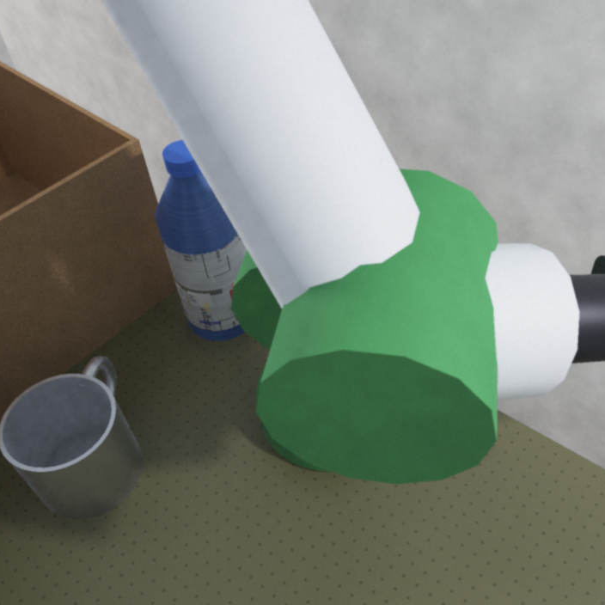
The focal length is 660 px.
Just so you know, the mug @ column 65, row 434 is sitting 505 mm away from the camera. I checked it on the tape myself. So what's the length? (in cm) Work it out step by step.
Depth ≈ 50.5 cm (as stated)
Endpoints: (44, 380), (103, 512)
Size in pixels = √((103 - 44)² + (512 - 380)²) = 145 px
Physical size = depth × size in pixels / focal length = 50.5 × 145 / 660 = 11.1 cm
